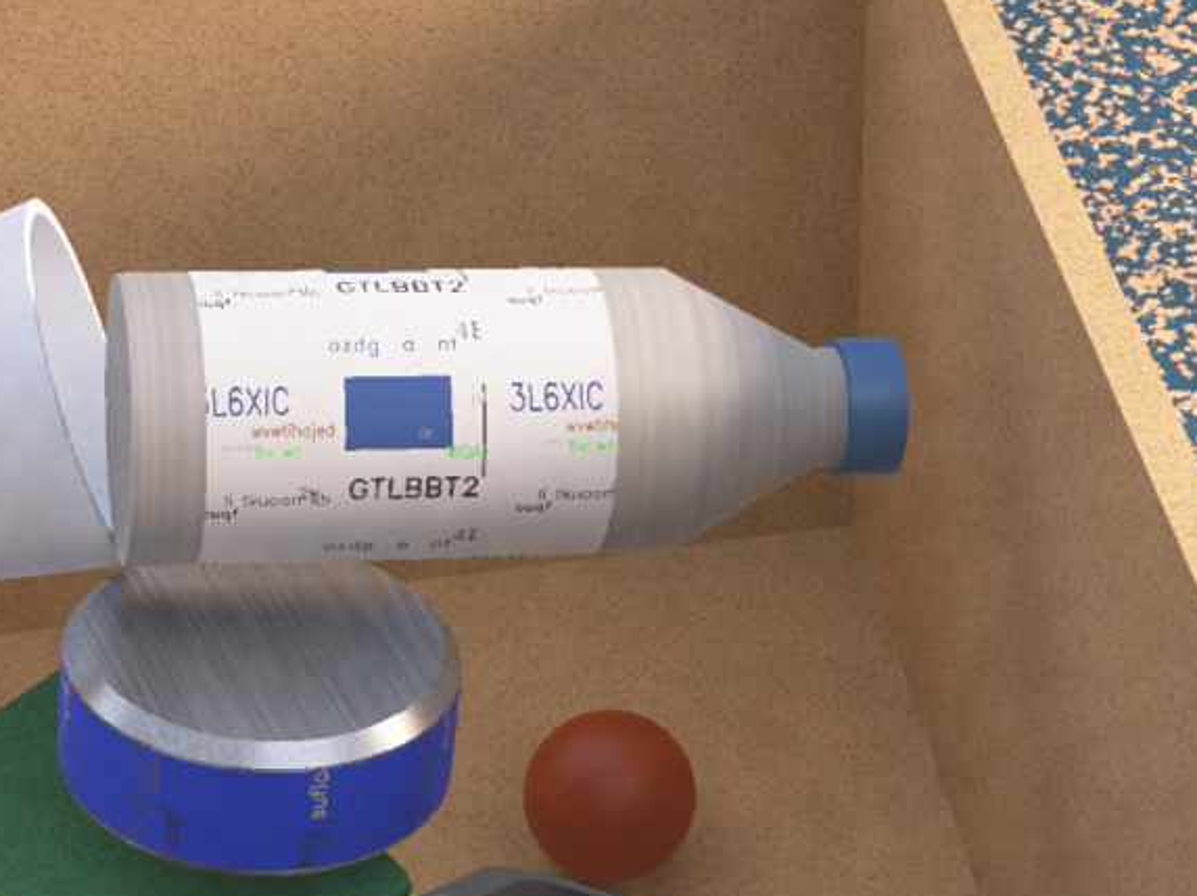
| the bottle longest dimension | 6.7 inches |
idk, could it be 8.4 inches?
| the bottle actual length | 6.7 inches |
